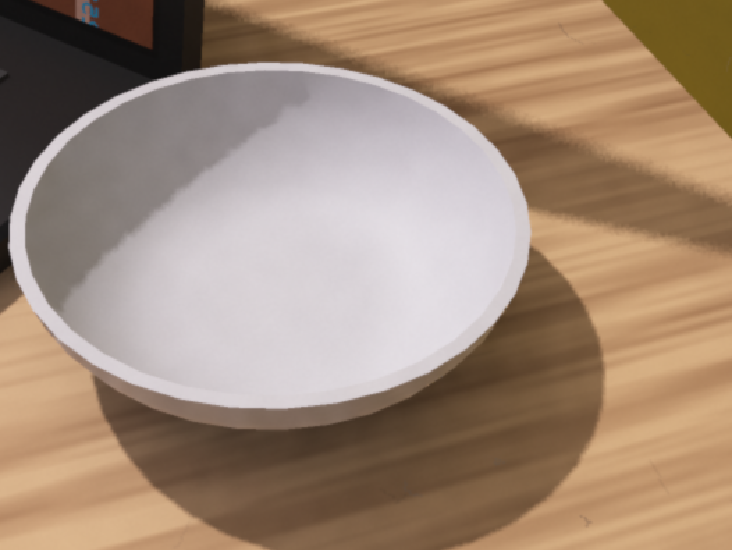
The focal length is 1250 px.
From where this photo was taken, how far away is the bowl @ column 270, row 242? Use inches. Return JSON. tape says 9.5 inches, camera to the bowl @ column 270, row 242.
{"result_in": 9.5}
